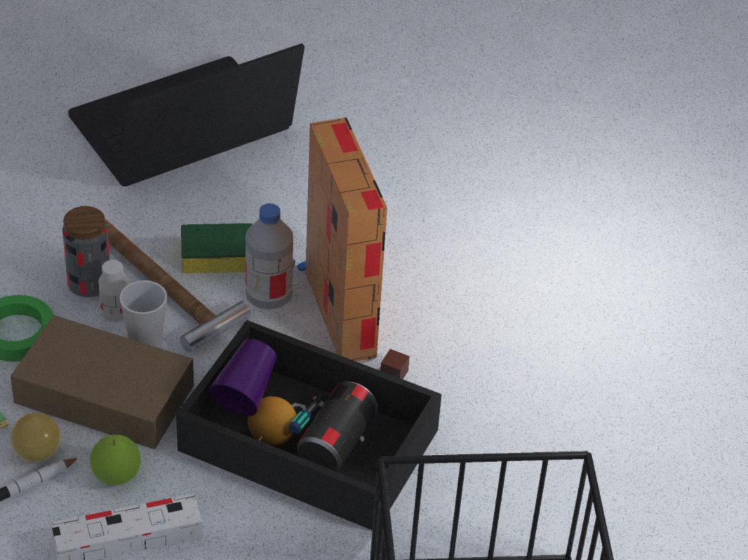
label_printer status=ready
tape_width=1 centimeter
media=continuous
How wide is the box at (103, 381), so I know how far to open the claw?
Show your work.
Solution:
Depth ≈ 261.6 cm
Endpoints: (87, 427), (117, 335)
Span in pixels = √((117 − 87)² + (427 − 335)²) = 97 px
Focal length ≈ 1890 px
Real span = depth × span in pixels / focal length = 261.6 × 97 / 1890 = 13.4 cm
